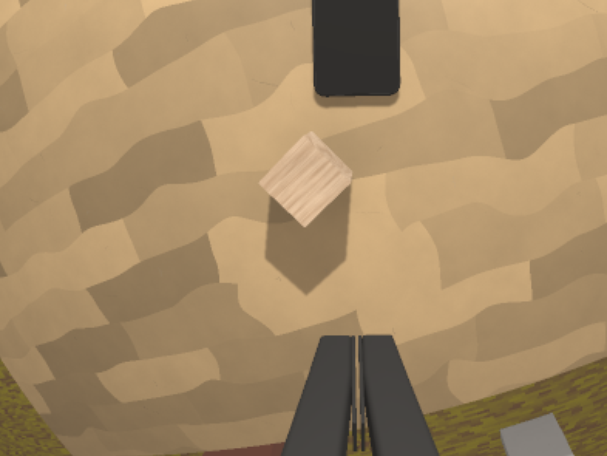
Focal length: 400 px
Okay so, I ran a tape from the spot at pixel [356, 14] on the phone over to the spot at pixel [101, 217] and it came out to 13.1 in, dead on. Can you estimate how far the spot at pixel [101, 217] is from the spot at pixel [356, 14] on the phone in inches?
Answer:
From what you told me, 13.1 in.
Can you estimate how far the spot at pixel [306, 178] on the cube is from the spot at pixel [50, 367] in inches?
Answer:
I get 20 in.
